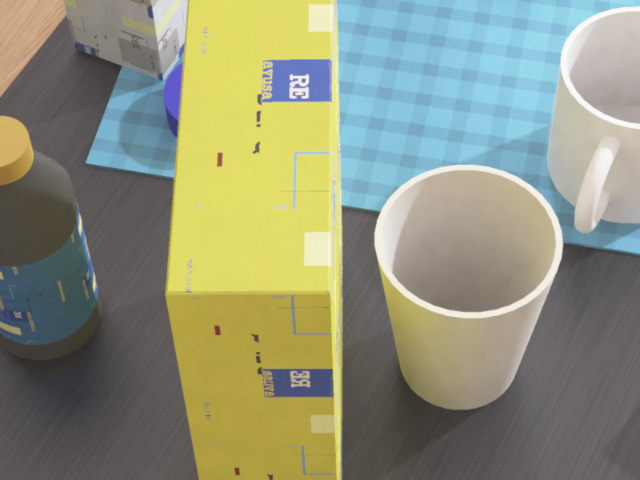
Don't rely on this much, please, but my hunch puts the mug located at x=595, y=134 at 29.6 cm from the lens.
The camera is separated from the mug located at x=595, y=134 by 83.8 cm.
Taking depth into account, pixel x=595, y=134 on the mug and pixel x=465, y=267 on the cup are 9.5 cm apart.
